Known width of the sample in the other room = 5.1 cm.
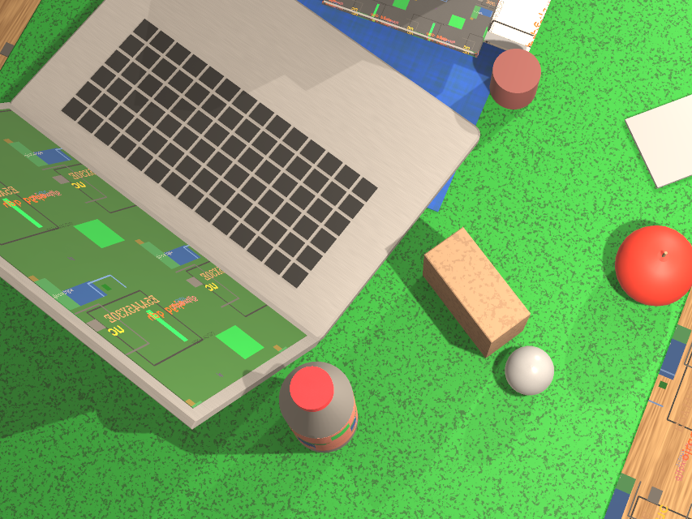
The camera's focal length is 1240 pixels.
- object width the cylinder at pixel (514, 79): 4 cm.
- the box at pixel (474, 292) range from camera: 97.8 cm.
